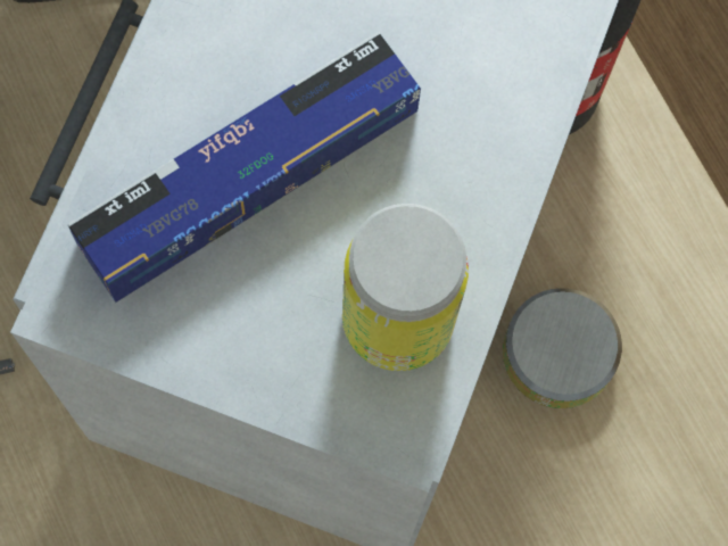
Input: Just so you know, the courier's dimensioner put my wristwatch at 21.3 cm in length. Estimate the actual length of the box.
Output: 20.5 cm
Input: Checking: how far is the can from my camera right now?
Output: 120 cm
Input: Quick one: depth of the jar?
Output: 80.1 cm
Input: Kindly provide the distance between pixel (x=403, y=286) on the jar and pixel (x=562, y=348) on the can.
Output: 42.1 cm
